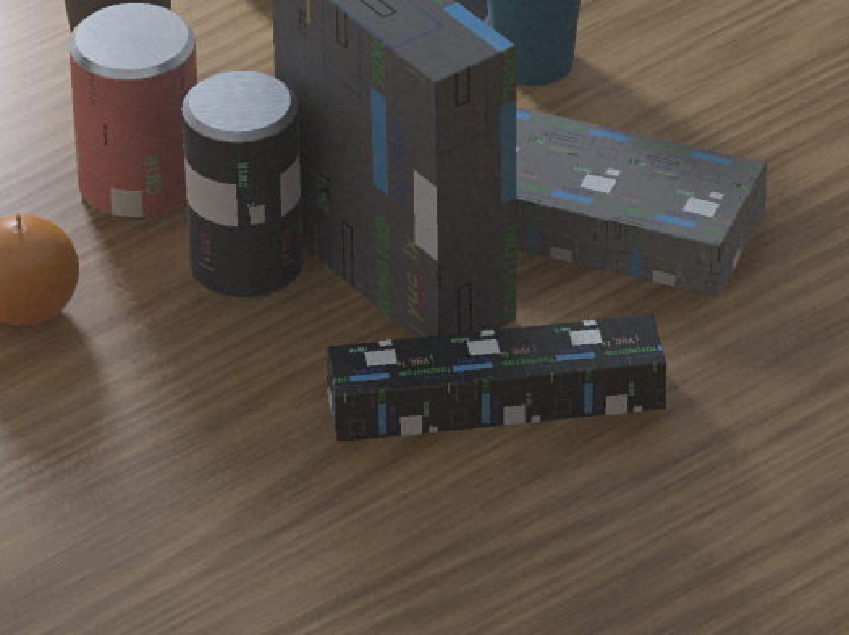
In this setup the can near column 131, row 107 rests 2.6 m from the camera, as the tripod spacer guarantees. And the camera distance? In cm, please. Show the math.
Depth = 260.0 cm (given)
Answer: 260.0 cm
